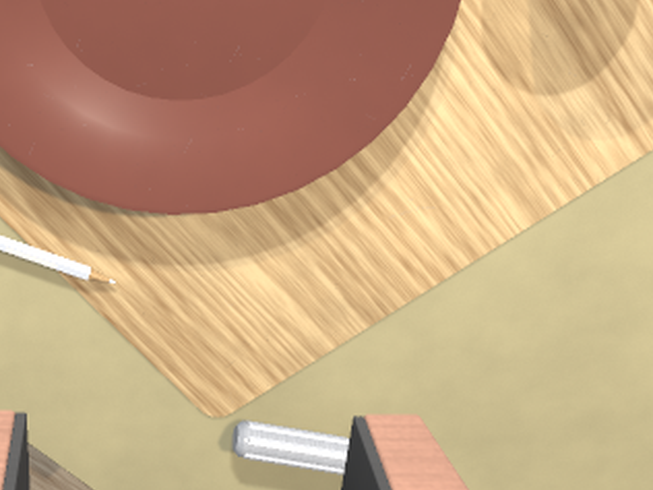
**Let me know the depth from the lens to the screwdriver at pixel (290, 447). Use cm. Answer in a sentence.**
The camera is separated from the screwdriver at pixel (290, 447) by 47.3 cm.

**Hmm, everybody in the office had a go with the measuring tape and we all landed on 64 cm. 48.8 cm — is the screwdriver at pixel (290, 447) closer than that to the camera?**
no

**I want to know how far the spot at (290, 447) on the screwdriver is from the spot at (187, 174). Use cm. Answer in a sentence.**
The vector from the spot at (290, 447) on the screwdriver to the spot at (187, 174) has a length of 23.6 cm.

